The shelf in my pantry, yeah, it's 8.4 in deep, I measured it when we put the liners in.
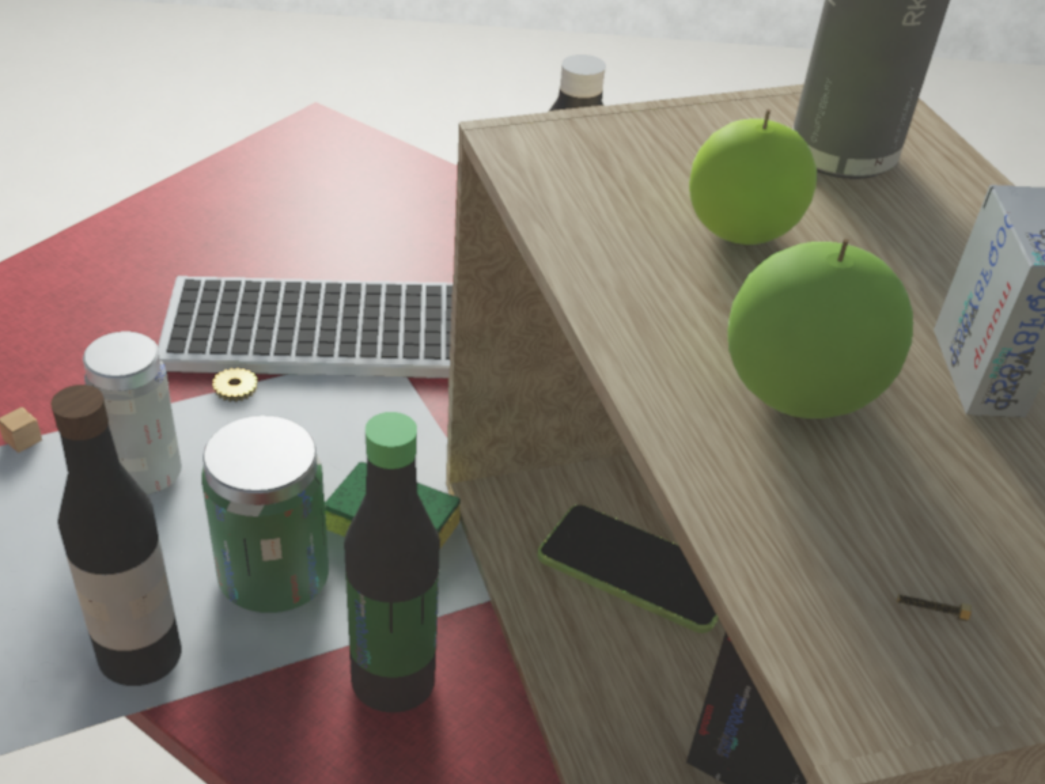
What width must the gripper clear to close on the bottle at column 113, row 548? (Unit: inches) Approximately 2.2 in.
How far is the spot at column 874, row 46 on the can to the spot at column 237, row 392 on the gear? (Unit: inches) Approximately 23 in.
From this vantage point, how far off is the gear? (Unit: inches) Approximately 42.1 in.
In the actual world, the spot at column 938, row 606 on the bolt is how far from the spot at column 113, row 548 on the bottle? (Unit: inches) Approximately 18.9 in.
